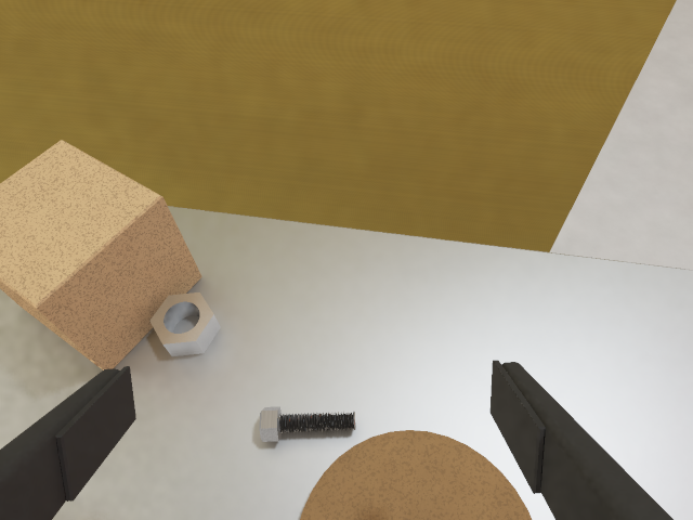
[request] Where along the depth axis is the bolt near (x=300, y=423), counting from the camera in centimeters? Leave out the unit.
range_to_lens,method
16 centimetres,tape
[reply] 16
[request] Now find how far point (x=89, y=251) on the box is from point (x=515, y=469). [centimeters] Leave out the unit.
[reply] 14.4
